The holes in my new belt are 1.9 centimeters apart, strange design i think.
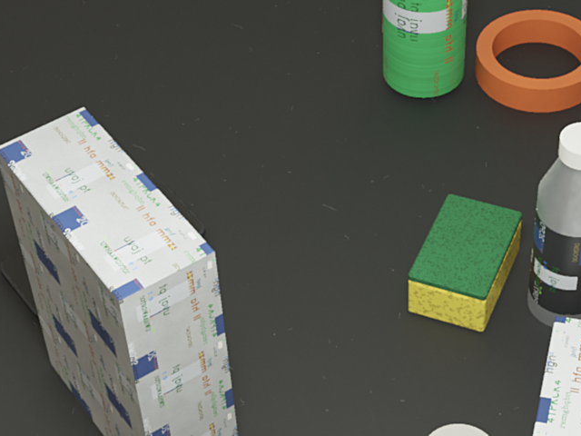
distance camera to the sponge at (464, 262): 102.9 centimeters
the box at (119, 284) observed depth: 80.4 centimeters
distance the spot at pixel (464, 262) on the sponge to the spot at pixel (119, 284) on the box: 31 centimeters
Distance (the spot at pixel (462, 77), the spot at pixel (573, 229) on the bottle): 28.4 centimeters
